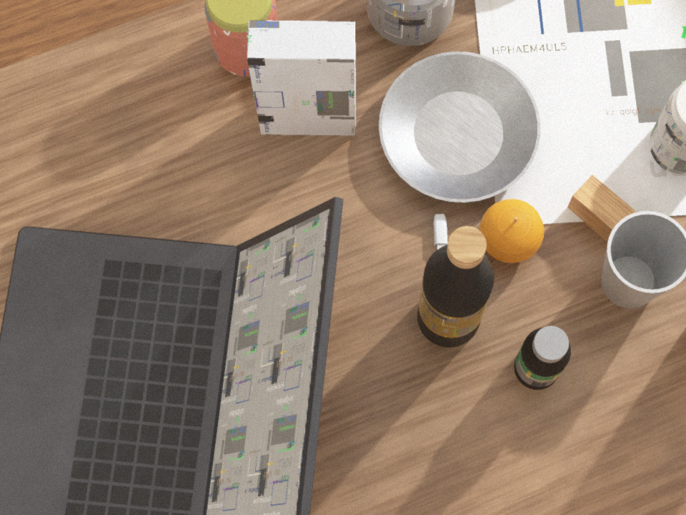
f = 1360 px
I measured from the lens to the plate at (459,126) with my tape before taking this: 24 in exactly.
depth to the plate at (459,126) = 24 in
